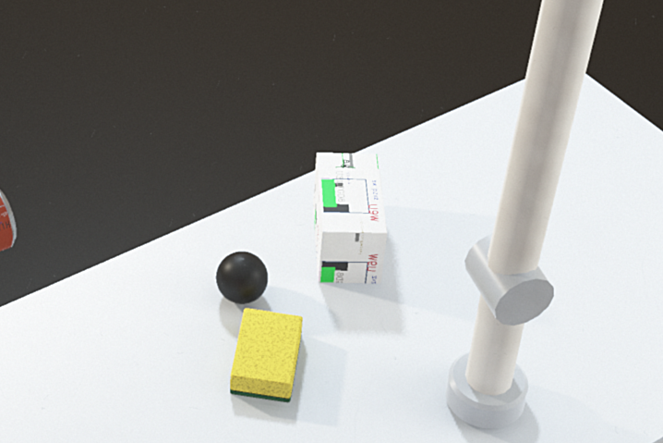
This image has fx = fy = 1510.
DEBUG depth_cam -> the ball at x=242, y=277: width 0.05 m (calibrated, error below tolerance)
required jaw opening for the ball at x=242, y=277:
0.05 m.
